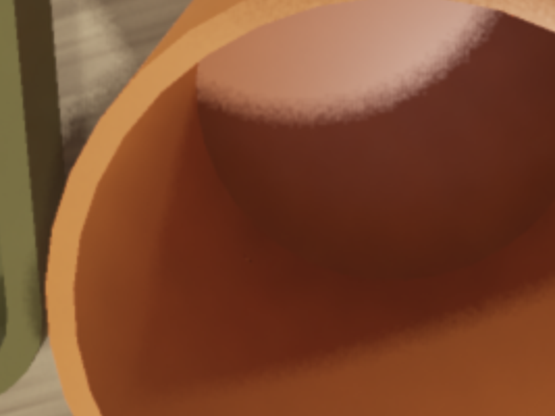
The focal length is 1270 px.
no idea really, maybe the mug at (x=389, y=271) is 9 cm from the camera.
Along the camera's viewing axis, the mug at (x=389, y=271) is 24 cm out.
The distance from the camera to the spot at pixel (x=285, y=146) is 24 cm.
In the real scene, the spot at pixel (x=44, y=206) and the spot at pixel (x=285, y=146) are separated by 4 cm, point to point.
